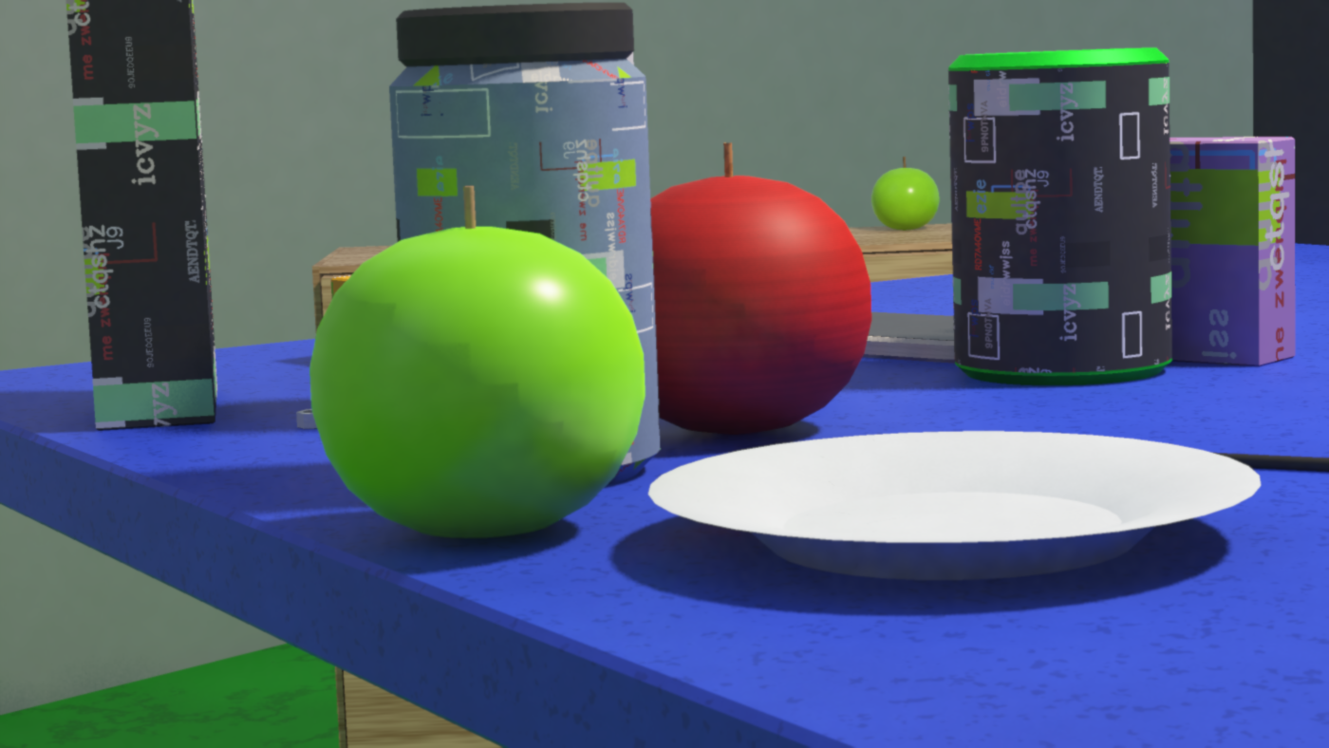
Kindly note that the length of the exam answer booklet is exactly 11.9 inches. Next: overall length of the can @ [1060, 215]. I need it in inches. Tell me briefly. 4.3 inches end to end.
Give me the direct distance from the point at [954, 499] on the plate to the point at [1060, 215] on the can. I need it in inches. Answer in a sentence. The distance is about 8.8 inches.
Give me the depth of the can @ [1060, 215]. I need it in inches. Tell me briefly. 31.1 inches.
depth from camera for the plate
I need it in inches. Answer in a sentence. I'd estimate 23.2 inches.
